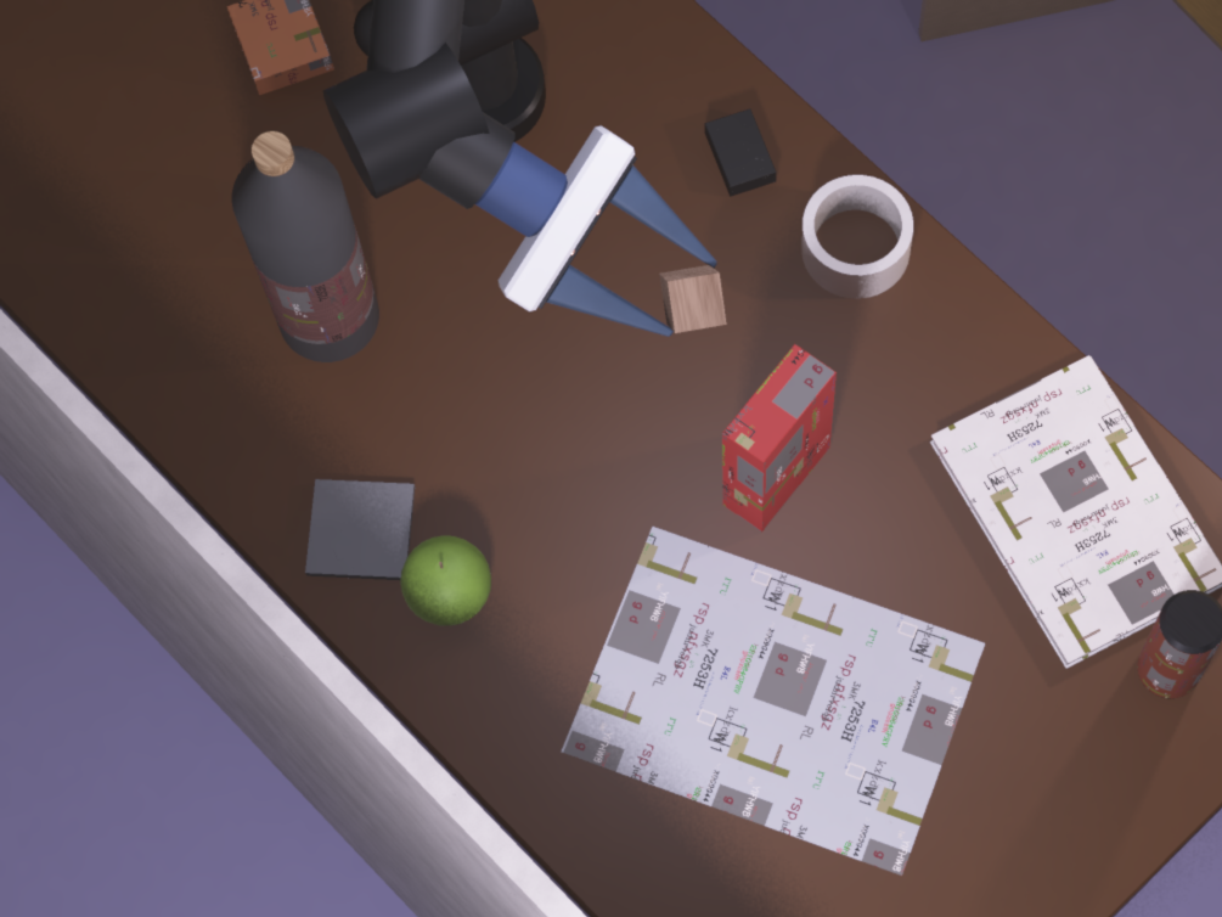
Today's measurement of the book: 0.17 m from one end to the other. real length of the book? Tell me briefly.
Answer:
I'll go with the given 0.17 m.
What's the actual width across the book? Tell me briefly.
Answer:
0.12 m
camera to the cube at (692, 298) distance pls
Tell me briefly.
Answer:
The camera is 1.47 m from the cube at (692, 298).
